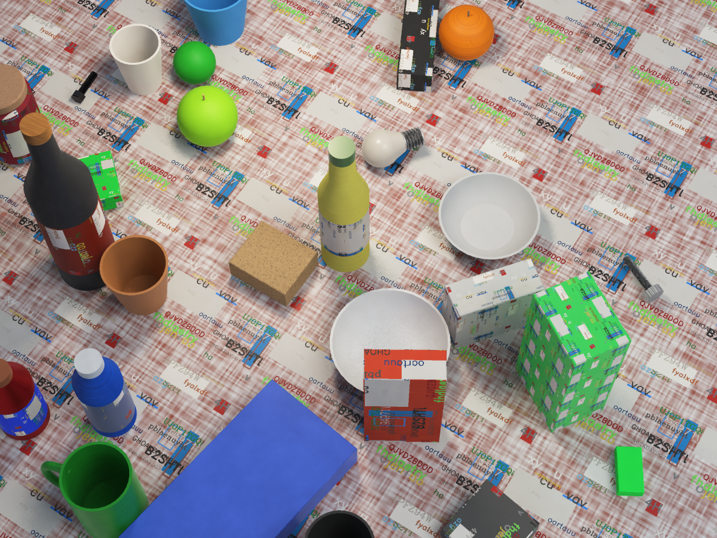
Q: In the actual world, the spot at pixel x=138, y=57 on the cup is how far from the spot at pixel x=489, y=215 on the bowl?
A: Estimated: 0.5 meters.
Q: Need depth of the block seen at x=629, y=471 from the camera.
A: The camera is 1.4 meters from the block seen at x=629, y=471.
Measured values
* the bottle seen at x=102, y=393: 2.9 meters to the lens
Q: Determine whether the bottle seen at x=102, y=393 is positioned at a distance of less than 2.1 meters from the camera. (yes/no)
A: No.
